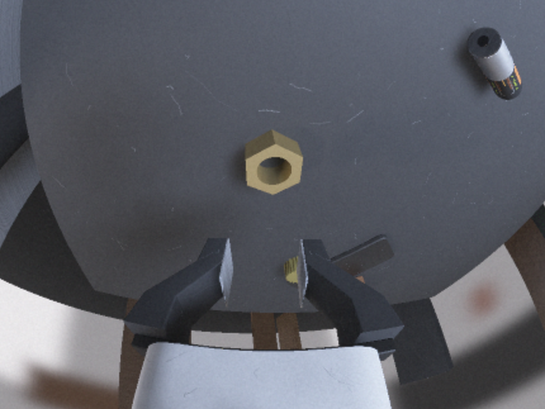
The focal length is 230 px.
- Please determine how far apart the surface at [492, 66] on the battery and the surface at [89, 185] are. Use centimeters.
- 35 cm.
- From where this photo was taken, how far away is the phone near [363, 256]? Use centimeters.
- 30 cm.
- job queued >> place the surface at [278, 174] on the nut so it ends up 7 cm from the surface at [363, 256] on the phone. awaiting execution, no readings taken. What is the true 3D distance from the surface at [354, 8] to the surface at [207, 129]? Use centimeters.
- 13 cm.
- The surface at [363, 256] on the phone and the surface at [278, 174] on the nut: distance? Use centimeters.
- 19 cm.
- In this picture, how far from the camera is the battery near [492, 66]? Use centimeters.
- 9 cm.
